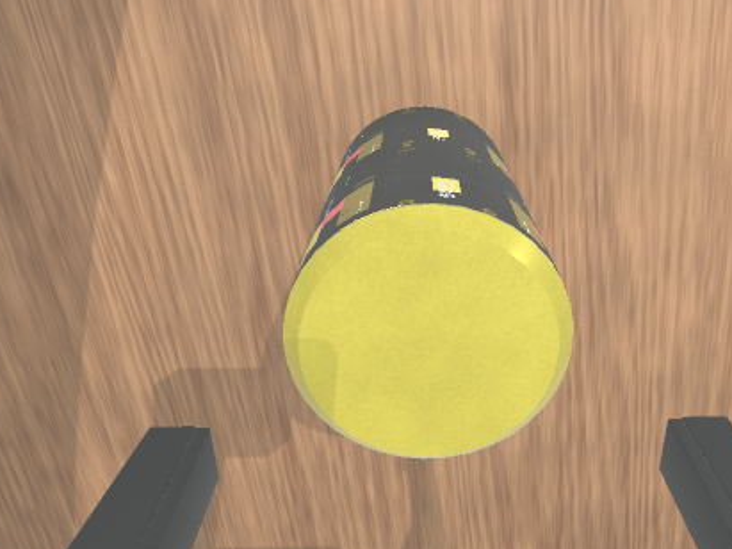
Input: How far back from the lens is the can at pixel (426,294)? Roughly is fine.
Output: 14 centimetres
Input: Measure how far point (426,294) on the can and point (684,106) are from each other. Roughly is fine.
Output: 16 centimetres
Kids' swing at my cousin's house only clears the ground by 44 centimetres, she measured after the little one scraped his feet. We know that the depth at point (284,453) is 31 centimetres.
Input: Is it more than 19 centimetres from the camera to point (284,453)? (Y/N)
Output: Y
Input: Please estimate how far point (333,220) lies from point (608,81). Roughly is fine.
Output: 14 centimetres
